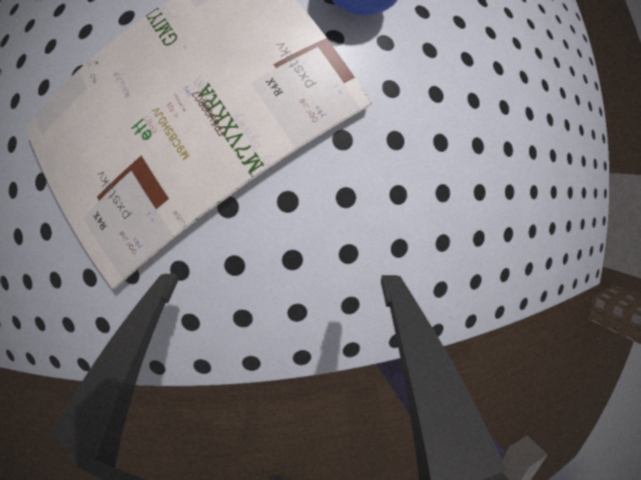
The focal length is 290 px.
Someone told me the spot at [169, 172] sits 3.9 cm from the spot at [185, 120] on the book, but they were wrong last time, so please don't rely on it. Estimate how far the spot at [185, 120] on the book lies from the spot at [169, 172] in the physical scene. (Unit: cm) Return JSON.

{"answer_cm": 3.4}

